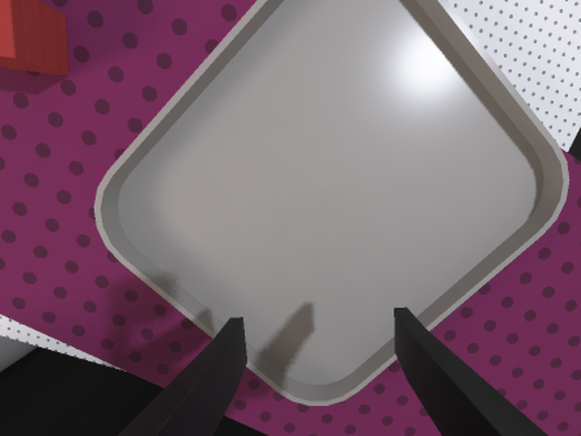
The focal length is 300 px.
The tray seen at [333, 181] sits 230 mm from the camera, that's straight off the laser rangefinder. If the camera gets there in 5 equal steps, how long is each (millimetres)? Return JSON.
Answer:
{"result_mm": 46}
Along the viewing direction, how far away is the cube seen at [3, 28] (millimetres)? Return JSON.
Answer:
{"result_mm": 195}
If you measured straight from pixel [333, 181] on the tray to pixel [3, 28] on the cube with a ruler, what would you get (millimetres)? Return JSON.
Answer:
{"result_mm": 219}
